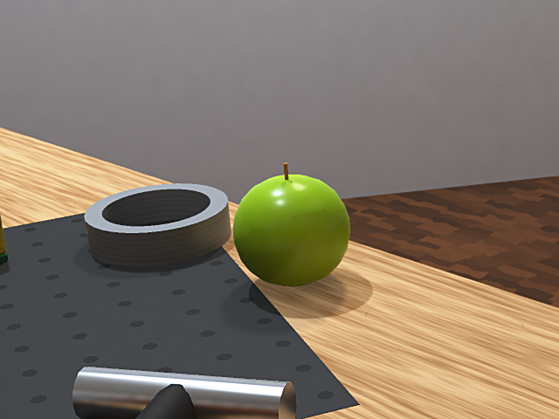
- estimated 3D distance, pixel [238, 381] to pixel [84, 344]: 15.3 centimetres
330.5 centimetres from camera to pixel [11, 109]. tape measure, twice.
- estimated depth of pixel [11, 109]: 330.5 centimetres
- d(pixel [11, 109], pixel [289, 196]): 264.1 centimetres
